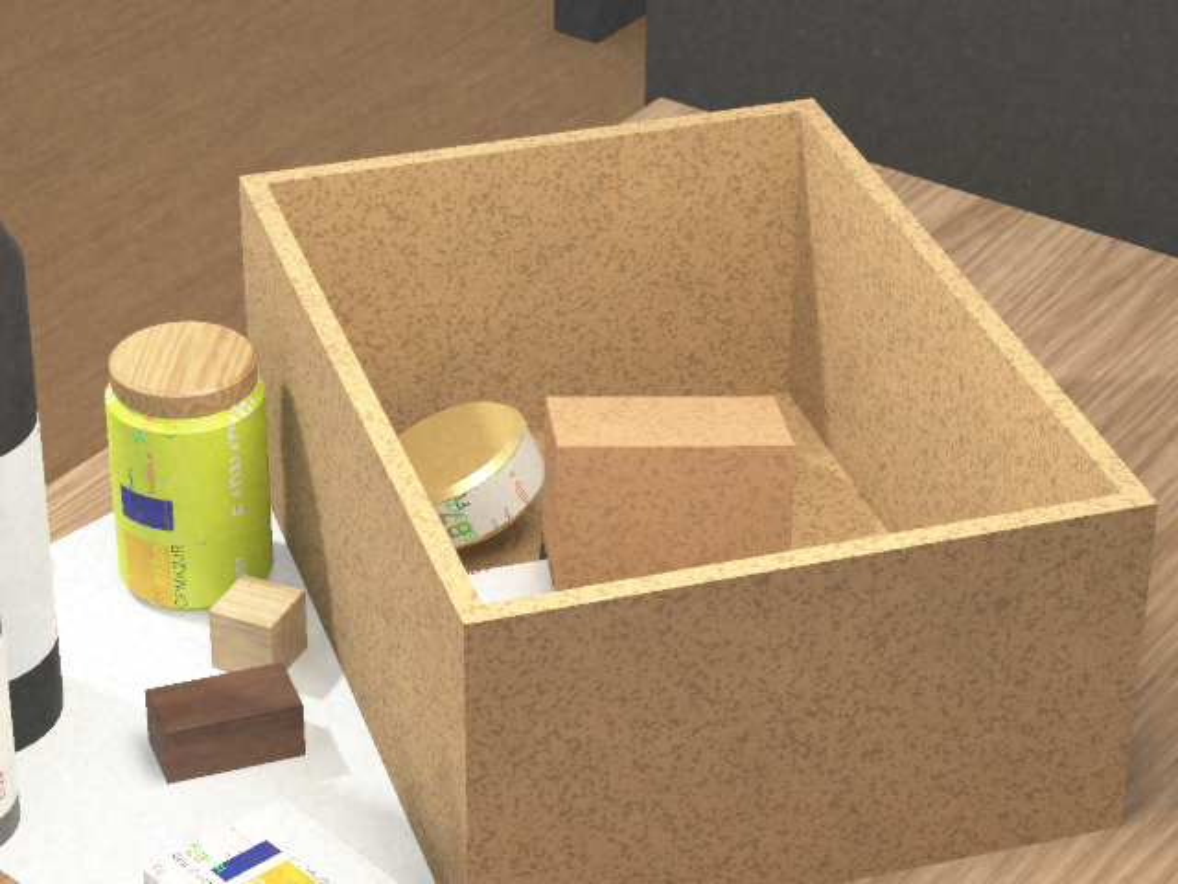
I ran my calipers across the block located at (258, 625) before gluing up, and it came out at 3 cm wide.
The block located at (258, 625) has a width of 3 cm.
